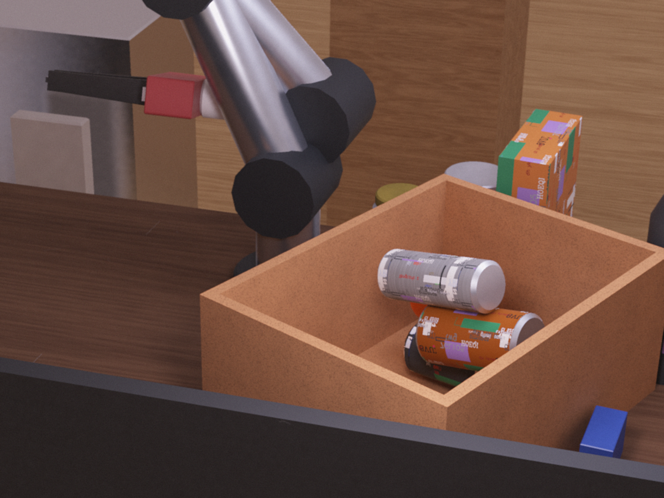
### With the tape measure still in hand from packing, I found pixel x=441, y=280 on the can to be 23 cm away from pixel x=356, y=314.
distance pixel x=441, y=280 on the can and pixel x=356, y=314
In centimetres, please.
23cm.

